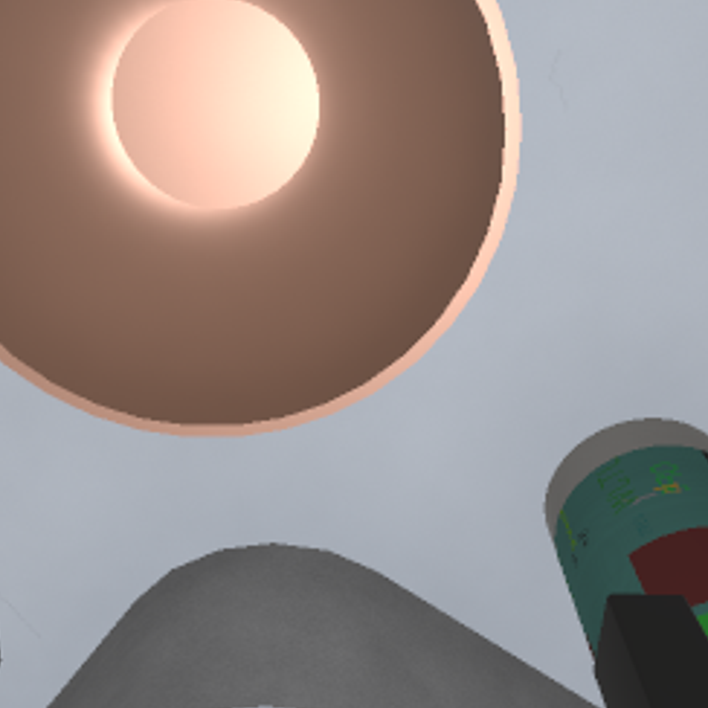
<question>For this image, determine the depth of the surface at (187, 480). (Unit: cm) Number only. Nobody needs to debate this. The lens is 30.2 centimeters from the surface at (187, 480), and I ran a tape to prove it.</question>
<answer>30.2</answer>
